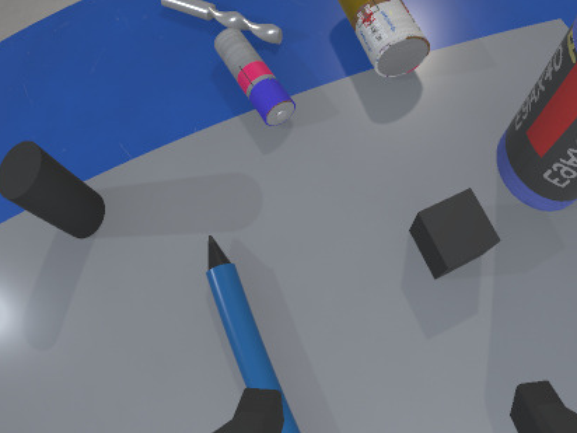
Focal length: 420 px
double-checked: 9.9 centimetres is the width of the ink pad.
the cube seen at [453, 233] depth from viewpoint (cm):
16.4
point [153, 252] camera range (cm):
20.7
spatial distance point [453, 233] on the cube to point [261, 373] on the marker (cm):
9.9
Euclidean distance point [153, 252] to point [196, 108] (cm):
8.5
